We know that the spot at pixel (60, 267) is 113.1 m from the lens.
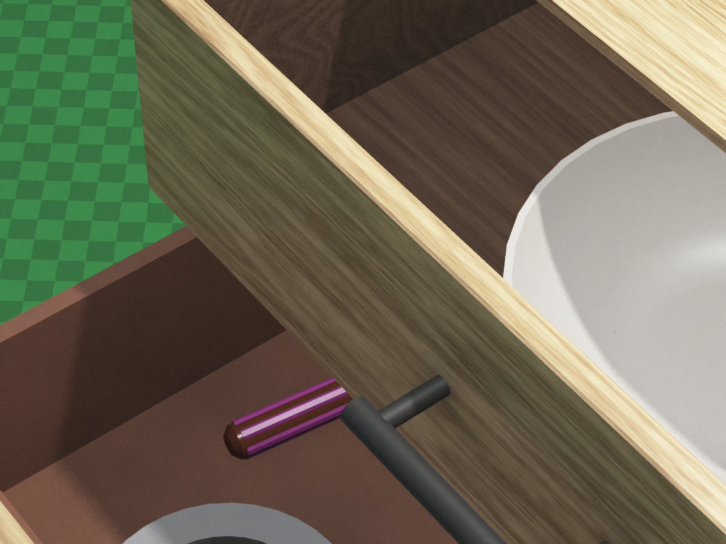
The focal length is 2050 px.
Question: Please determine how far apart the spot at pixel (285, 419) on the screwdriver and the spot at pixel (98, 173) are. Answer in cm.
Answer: 34.6 cm

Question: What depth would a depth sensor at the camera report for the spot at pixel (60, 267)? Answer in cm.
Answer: It looks closer to 113.1 cm, so I'd double-check that 113.1 m.

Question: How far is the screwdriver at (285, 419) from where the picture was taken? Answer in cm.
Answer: 87.8 cm

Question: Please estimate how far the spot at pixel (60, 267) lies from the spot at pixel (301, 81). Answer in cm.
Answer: 34.7 cm

